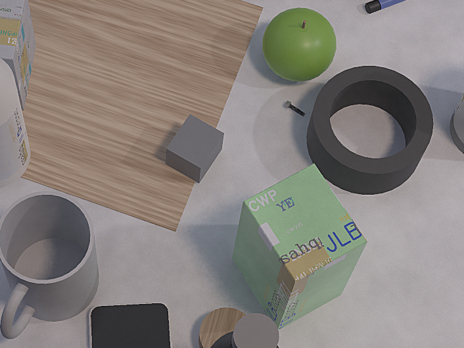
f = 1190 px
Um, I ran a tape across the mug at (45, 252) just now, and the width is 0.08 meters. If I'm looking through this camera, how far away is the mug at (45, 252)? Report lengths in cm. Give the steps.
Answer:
True size ~ 8.0 cm (from the question)
Edge pixels: (2, 266), (96, 261)
Size in pixels = sqrt((96 - 2)**2 + (266 - 261)**2) = 94 px
Distance from the camera = focal length * true size / size in pixels = 1190 * 8.0 / 94 = 101.3 cm
